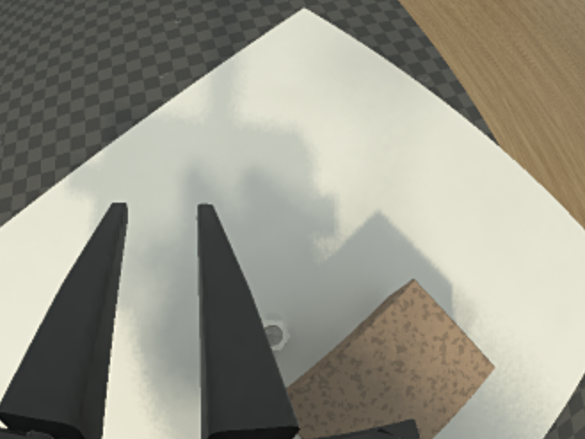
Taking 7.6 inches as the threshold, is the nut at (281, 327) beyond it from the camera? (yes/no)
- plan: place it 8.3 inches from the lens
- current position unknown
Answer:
no
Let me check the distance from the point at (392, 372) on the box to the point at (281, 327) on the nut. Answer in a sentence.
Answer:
From the point at (392, 372) on the box to the point at (281, 327) on the nut it is 2 inches.
